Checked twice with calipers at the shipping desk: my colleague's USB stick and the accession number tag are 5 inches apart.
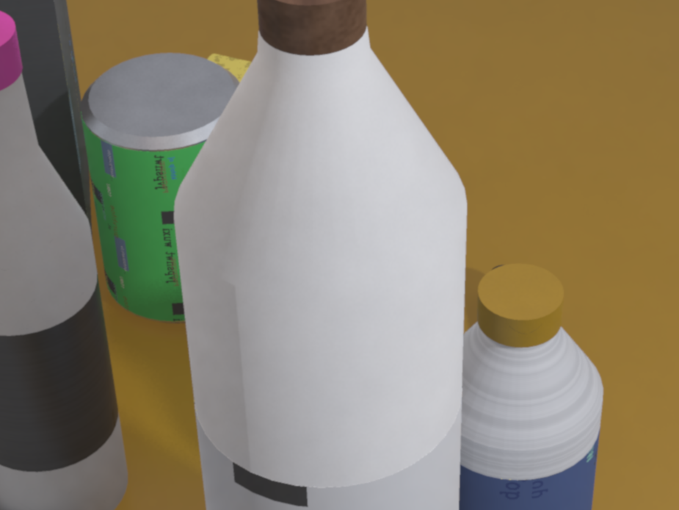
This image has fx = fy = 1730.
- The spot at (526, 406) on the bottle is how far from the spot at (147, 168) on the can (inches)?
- 9.2 inches
